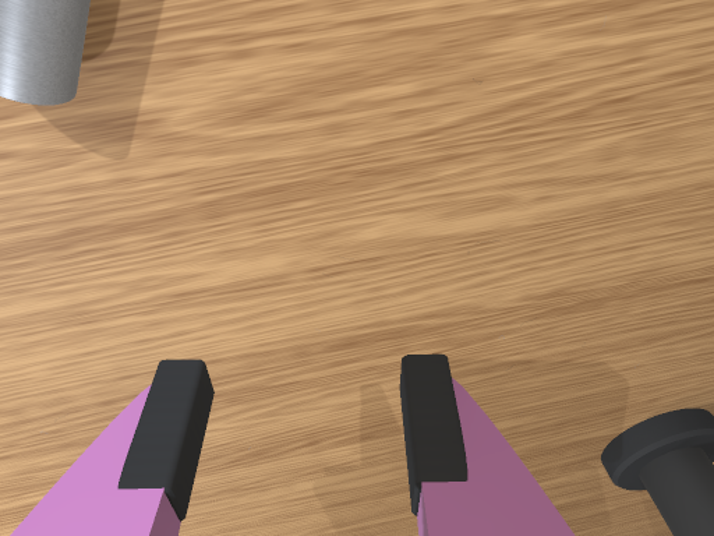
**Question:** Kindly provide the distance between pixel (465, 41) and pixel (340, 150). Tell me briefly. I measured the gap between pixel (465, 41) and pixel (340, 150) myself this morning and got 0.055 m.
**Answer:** It's 0.055 m.

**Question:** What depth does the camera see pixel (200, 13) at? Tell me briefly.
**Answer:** The depth is 0.15 m.

